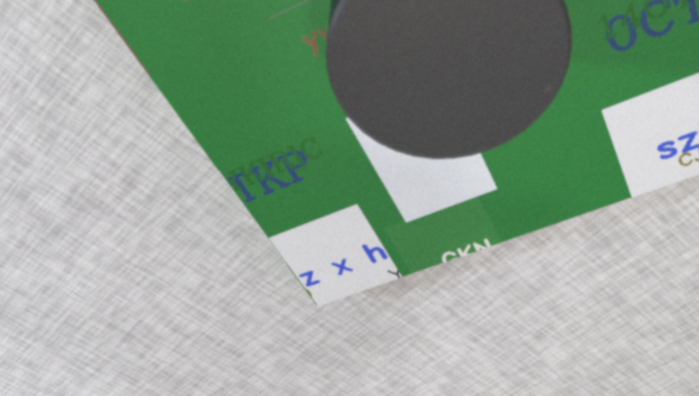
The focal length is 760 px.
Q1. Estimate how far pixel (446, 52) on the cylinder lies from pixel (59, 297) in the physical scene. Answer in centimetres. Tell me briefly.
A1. That's roughly 21.8 cm.

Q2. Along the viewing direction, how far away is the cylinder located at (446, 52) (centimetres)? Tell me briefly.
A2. Looks like 15.9 cm.

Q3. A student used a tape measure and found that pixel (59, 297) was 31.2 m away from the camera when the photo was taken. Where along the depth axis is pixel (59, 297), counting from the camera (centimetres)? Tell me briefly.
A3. That 31.2 m doesn't fit this picture. I'd estimate 31.2 cm.

